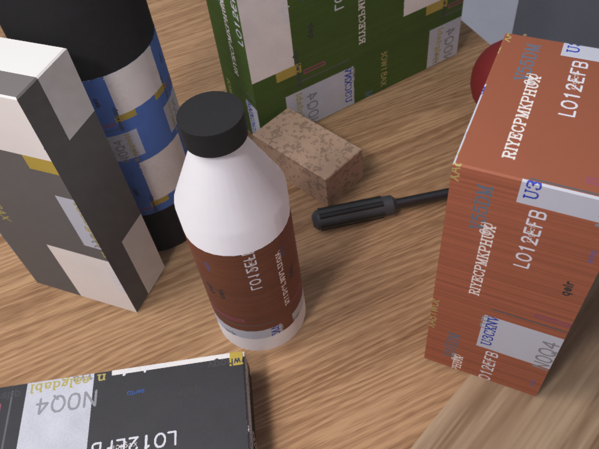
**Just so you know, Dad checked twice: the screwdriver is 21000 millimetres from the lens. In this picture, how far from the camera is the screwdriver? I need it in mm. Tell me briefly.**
It looks closer to 430 millimetres, so I'd double-check that 21000 millimetres.

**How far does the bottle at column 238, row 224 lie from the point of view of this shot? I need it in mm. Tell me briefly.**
I'd estimate 291 millimetres.

